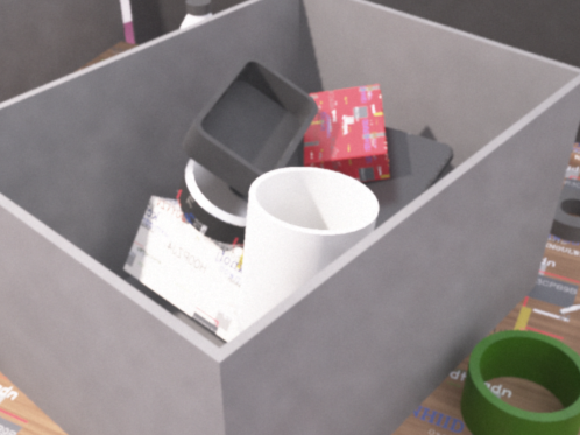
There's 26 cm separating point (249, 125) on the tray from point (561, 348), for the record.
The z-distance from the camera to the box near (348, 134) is 55 cm.
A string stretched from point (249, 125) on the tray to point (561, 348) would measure 26 cm.
